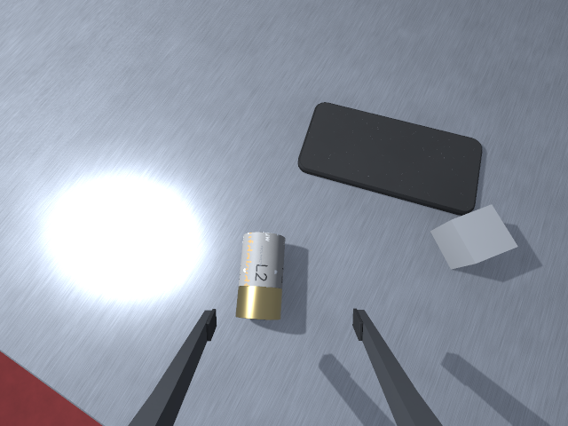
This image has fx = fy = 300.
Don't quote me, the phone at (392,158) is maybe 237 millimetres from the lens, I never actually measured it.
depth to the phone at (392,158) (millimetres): 263
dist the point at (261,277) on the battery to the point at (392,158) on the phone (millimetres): 155
